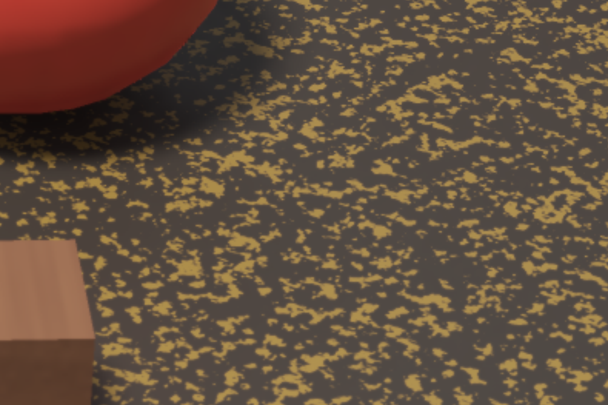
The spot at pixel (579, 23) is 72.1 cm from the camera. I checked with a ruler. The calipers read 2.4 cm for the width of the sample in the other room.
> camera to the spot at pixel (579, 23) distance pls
72.1 cm
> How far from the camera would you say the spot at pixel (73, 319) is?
59.3 cm
